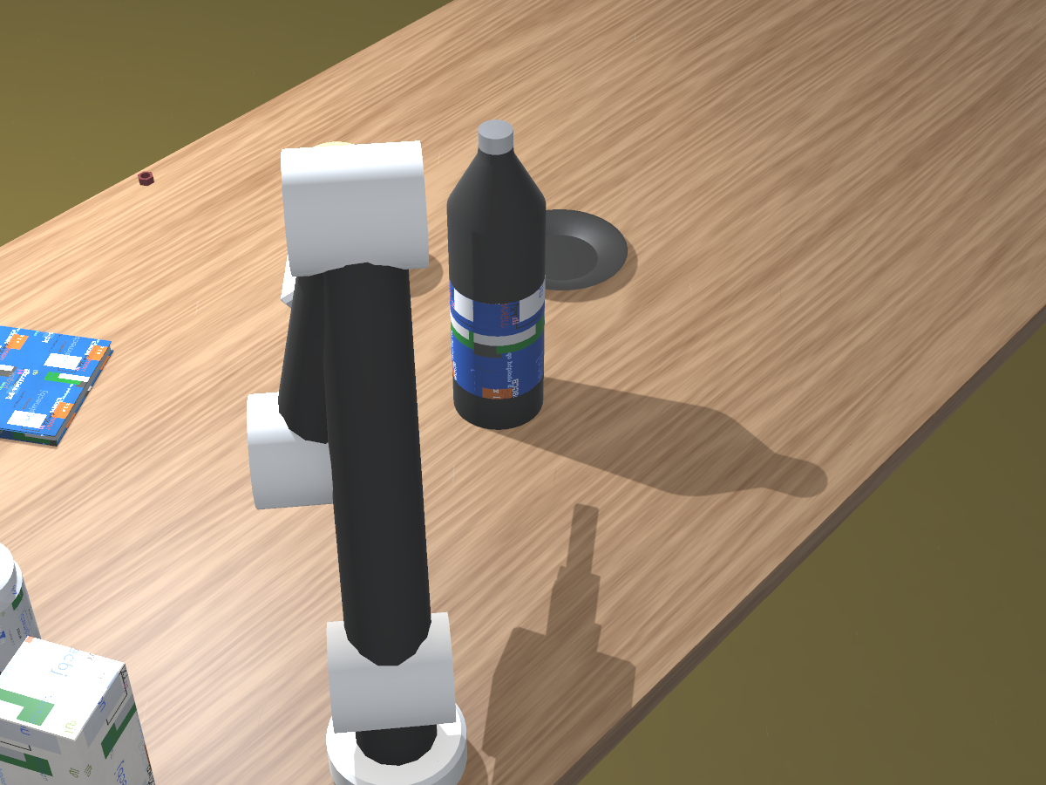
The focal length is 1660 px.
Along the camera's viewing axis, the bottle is 4.8 feet out.
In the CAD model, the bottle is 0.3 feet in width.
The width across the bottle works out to 0.3 feet.
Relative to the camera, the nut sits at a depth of 6.6 feet.
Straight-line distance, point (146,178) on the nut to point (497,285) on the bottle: 2.1 feet.
